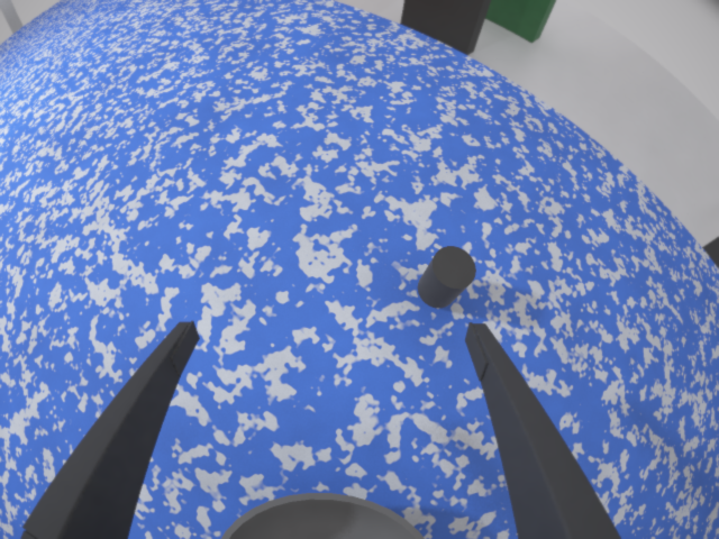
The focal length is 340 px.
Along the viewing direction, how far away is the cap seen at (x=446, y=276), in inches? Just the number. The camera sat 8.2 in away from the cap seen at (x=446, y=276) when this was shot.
8.2
